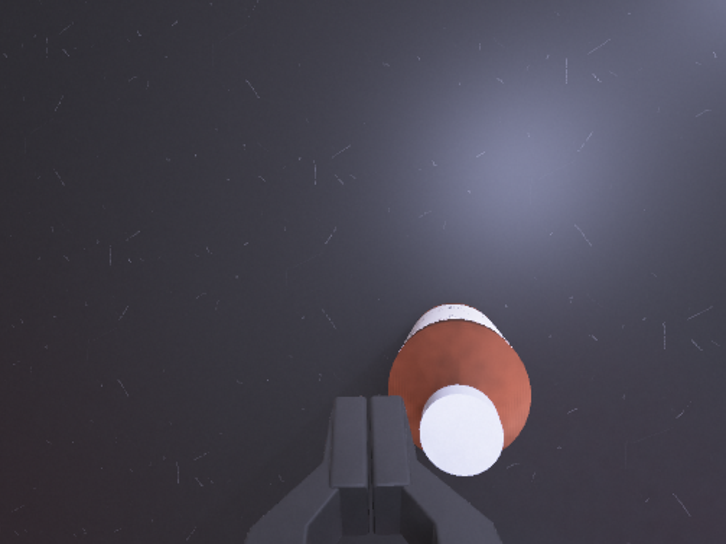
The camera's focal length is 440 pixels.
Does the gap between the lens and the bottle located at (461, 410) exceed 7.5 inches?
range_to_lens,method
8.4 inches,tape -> Yes.
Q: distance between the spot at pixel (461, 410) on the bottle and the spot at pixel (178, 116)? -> Straight line: 18.6 inches.
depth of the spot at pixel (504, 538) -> It's 17.6 inches away.
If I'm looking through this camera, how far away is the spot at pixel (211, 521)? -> 20.1 inches.
